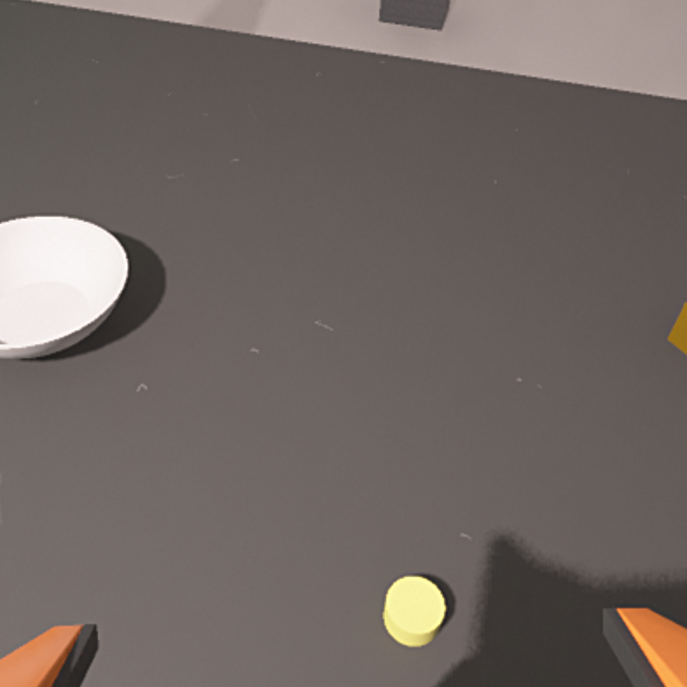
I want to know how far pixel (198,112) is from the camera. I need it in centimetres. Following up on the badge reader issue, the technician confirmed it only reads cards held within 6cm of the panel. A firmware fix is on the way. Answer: 57.5cm from the camera.
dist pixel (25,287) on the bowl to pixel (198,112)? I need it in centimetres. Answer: Approximately 21.8cm.
